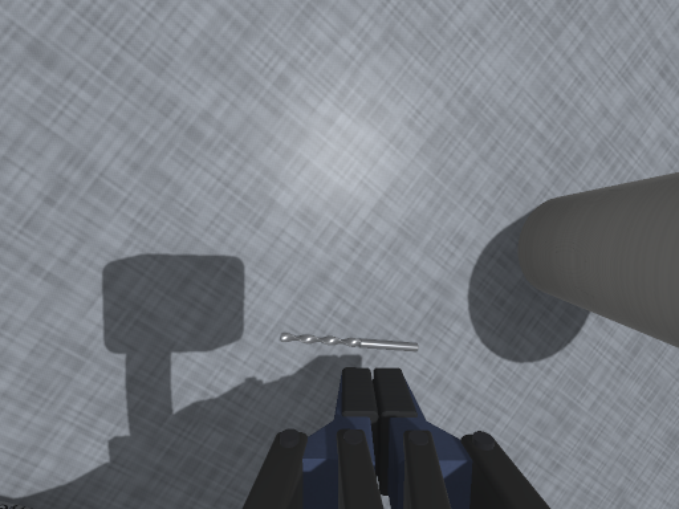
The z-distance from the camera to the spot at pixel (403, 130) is 0.13 m.
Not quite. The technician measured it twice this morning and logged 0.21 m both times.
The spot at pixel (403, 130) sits 0.21 m from the camera.
